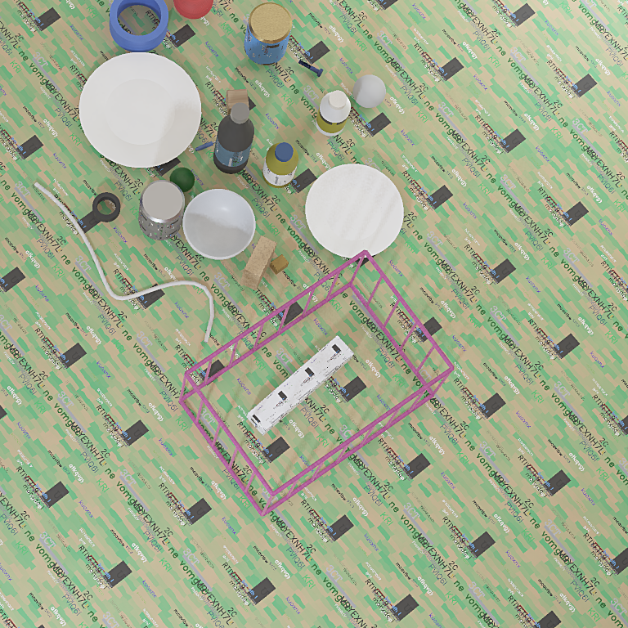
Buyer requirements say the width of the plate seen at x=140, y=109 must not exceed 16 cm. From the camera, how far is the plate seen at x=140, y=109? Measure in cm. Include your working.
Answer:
Actual size: about 20.6 cm
Edge pixels: (79, 109), (200, 109)
Size in pixels = 200 - 79 = 121 px
Focal length: about 2160 px
Depth = focal length * actual size / size in pixels = 2160 * 20.6 / 121 = 367.7 cm
